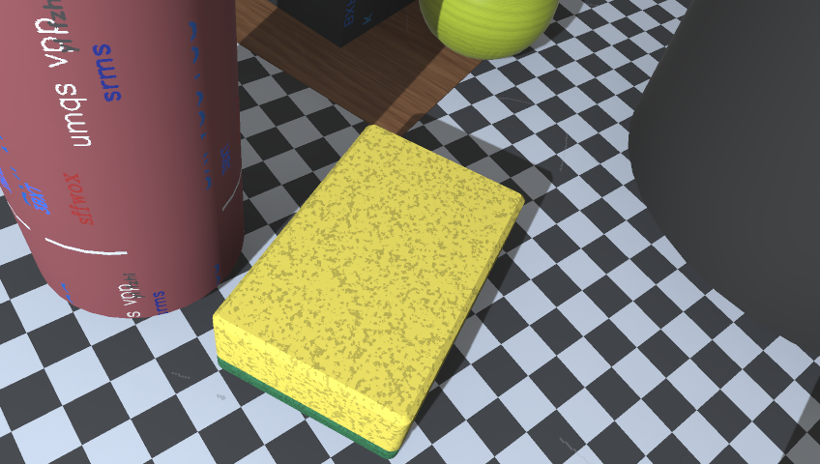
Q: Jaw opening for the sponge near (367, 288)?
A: Roughly 66 mm.
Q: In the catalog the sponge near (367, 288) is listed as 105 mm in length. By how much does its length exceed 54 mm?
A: 51 mm.
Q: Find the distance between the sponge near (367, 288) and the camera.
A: Roughly 217 mm.
